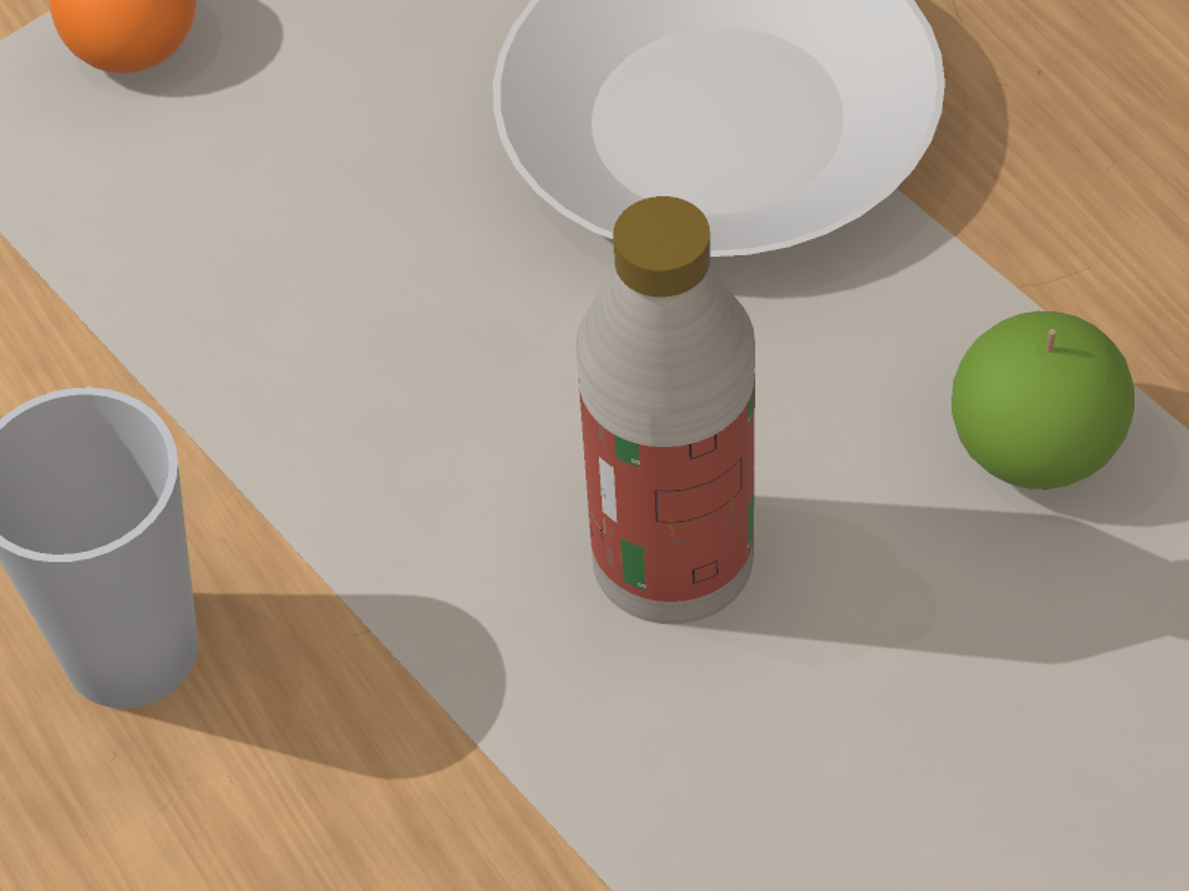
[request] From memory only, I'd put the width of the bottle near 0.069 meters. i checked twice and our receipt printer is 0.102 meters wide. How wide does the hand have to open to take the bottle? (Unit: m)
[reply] 0.056 meters.
